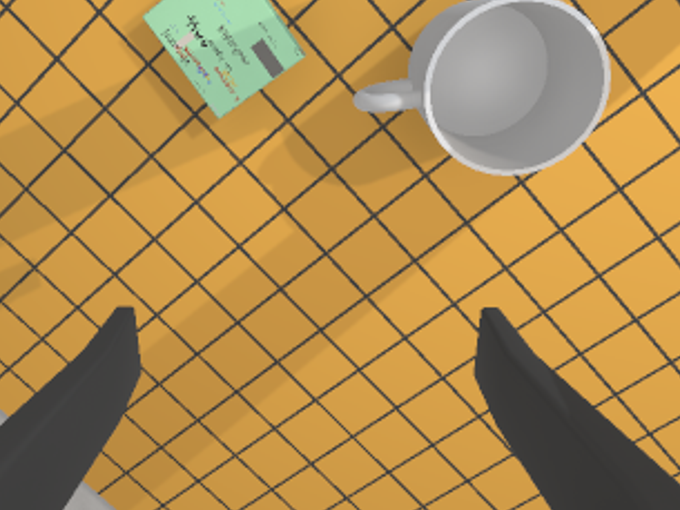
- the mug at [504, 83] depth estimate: 36.6 cm
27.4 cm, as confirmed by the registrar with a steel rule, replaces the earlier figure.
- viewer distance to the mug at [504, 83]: 27.4 cm
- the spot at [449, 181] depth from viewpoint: 29.8 cm
